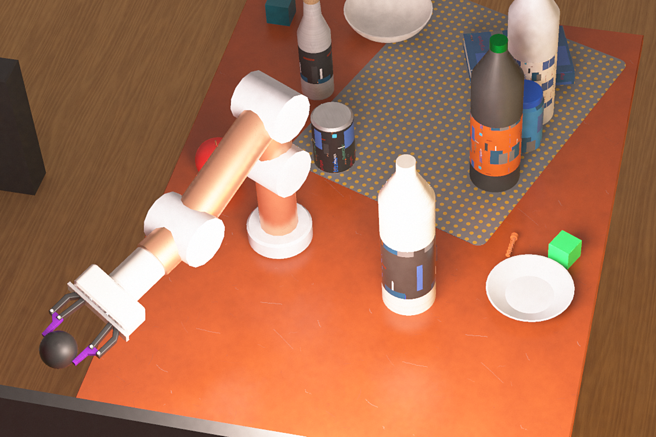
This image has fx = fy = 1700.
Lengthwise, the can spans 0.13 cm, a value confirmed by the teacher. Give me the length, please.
I think there's been a mix-up: it looks like 0.13 metres, not 0.13 cm.
